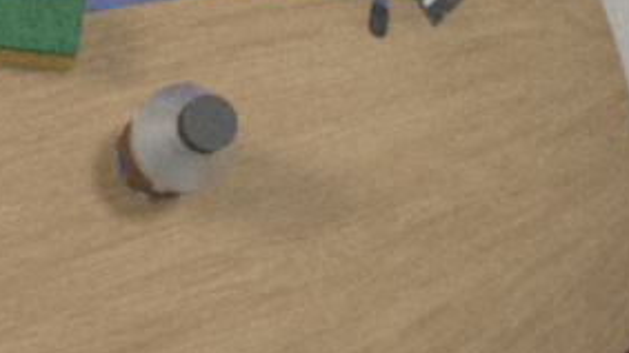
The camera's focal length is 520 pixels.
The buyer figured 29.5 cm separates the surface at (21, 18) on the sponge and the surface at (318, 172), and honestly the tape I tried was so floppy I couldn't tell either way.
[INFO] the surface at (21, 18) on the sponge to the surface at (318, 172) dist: 26.7 cm
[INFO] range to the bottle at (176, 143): 27 cm
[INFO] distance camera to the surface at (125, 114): 36.8 cm
